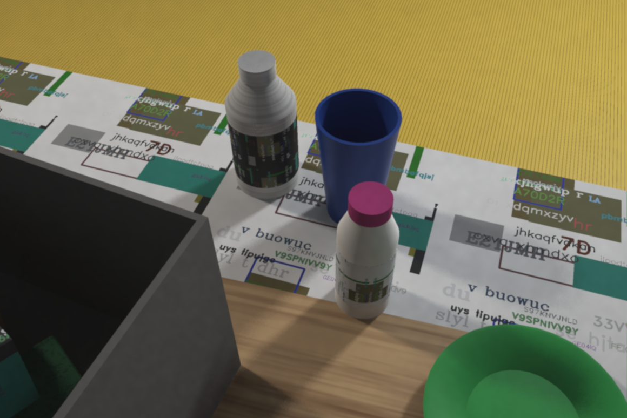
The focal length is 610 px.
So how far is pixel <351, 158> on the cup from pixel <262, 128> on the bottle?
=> approx. 83 millimetres
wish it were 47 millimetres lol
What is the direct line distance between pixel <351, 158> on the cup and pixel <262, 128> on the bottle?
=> approx. 83 millimetres
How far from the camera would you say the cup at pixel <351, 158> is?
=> approx. 465 millimetres
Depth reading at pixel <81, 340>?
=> approx. 466 millimetres
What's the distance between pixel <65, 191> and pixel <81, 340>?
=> approx. 155 millimetres
